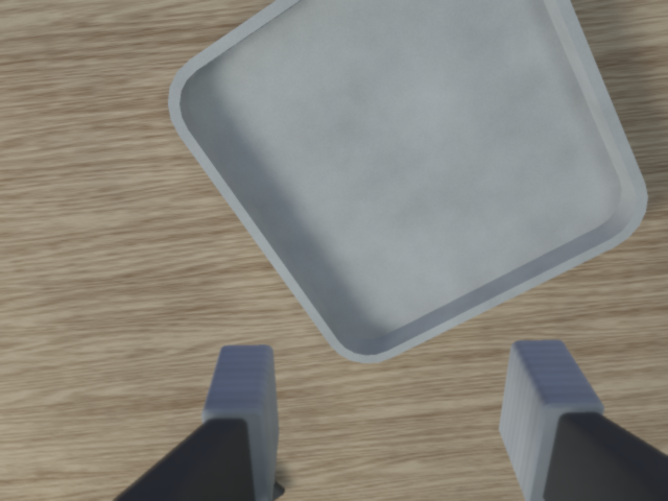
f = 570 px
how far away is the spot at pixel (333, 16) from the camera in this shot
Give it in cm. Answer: 27.7 cm.
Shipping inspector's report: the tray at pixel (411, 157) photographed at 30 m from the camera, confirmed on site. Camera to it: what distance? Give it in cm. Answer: Roughly 30.4 cm. The 30 m figure must have the wrong number or unit.
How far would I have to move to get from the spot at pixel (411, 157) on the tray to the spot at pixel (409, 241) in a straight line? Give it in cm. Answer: 4.9 cm.
